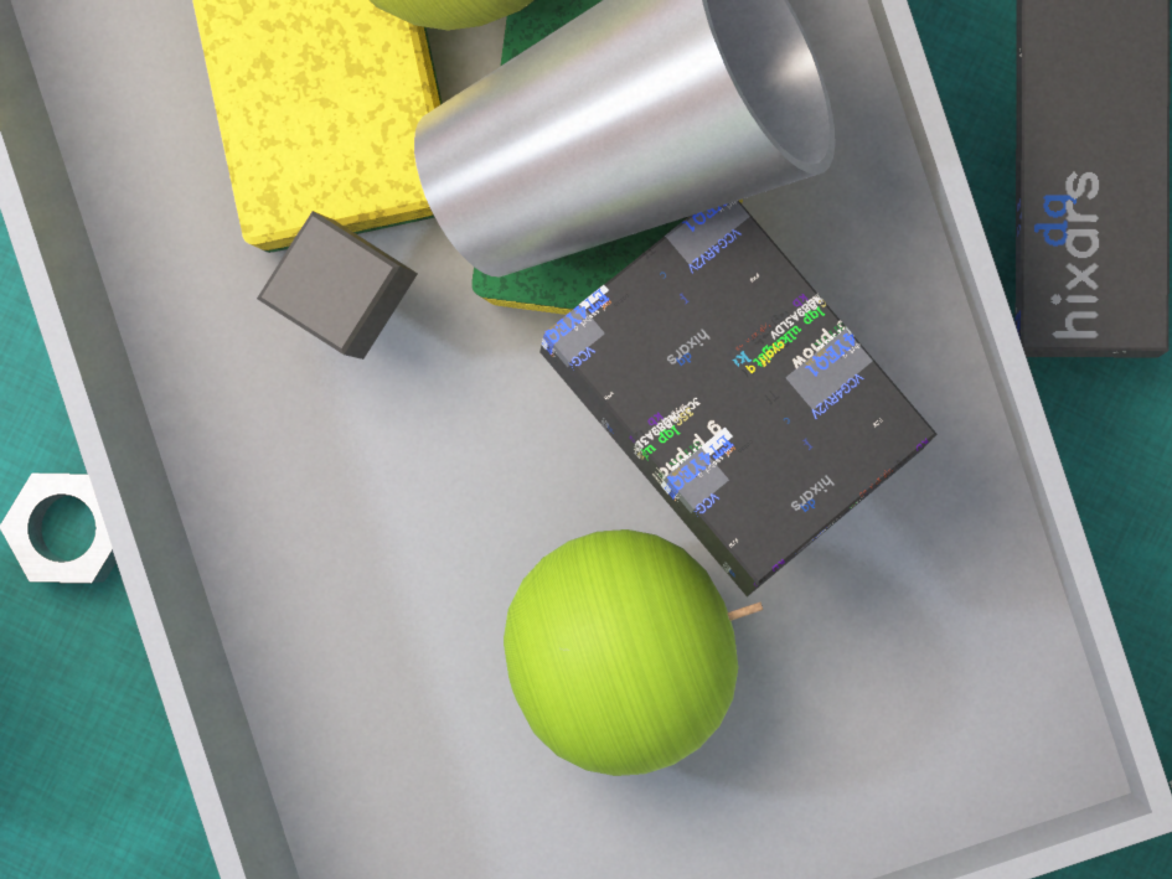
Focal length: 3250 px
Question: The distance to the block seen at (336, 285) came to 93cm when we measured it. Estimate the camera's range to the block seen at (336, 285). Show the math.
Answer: Depth: about 93.0 cm (from the question)
No estimate is needed, so the answer is 93.0 cm.
